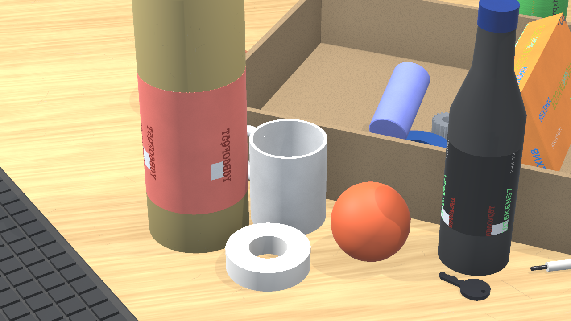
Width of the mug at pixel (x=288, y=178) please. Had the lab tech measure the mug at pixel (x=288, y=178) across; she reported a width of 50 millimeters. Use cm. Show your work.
Real size = 5.0 cm (from the question)
There's nothing to calculate: the width is 5.0 cm.
